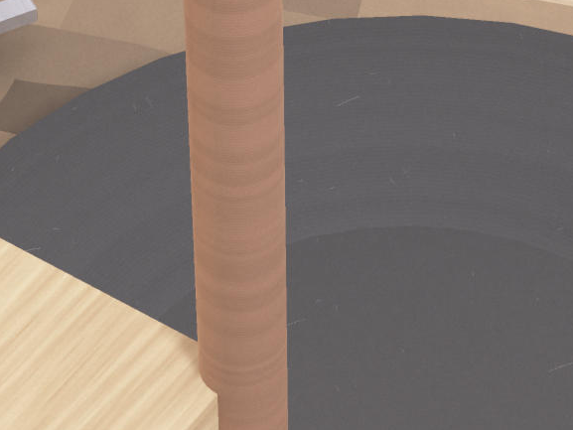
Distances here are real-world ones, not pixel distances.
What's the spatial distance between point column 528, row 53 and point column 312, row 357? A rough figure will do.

They're about 10 cm apart.

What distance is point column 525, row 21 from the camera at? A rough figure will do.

84 cm.

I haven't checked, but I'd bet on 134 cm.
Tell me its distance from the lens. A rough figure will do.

Its depth is about 84 cm.

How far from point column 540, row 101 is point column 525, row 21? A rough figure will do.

Close to 5 cm.

